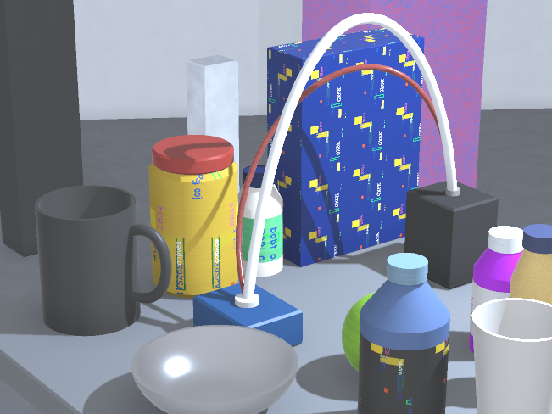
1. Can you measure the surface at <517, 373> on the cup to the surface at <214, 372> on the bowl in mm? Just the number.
268
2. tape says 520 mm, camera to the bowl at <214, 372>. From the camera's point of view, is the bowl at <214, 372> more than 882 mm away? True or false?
False.
